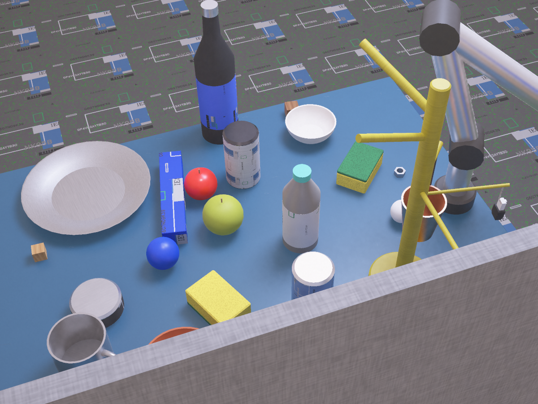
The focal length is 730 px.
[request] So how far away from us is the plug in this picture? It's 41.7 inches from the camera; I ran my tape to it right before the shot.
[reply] 41.7 inches.
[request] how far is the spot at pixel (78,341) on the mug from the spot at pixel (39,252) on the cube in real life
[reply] 7.6 inches.
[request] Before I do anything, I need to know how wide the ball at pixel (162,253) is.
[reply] 2.2 inches.
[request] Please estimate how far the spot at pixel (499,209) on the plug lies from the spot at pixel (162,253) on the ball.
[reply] 21.5 inches.
